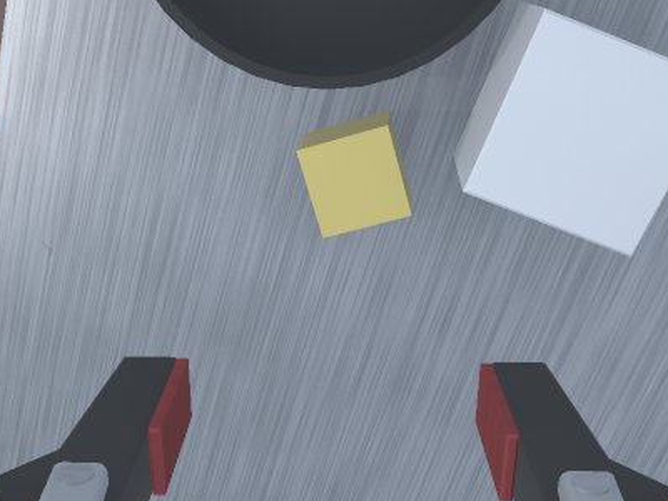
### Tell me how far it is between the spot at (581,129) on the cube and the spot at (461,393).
10.1 centimetres

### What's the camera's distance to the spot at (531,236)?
23.8 centimetres

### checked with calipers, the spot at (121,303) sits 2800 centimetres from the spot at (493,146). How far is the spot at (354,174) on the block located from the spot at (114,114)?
7.5 centimetres

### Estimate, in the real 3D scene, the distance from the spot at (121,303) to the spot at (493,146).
It looks closer to 12.9 centimetres, so I'd double-check that 2800 centimetres.

